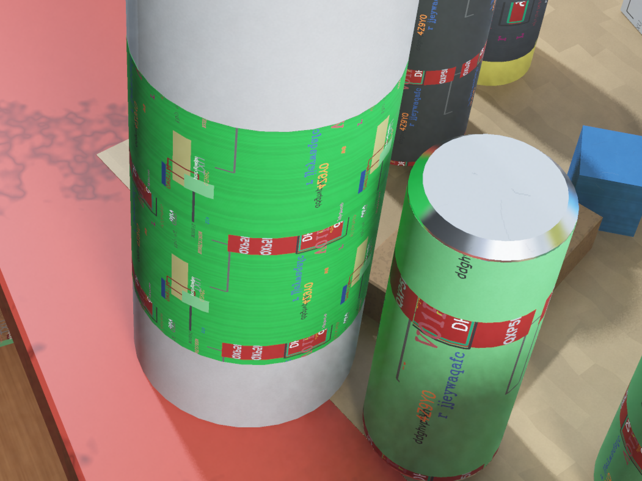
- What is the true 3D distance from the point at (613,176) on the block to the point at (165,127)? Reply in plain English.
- The Euclidean distance from the point at (613,176) on the block to the point at (165,127) measures 9.3 inches.
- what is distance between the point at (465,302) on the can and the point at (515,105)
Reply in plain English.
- Between the point at (465,302) on the can and the point at (515,105), the distance is 9.5 inches.
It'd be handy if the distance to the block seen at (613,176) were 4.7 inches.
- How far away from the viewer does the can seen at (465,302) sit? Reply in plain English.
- The distance from the camera to the can seen at (465,302) is 16.6 inches.
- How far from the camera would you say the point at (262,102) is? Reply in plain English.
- In camera coordinates, the point at (262,102) has a depth of 15.2 inches.
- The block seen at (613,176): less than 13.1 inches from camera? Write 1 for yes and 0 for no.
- 0
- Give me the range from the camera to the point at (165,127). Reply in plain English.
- The depth of the point at (165,127) is 16.1 inches.
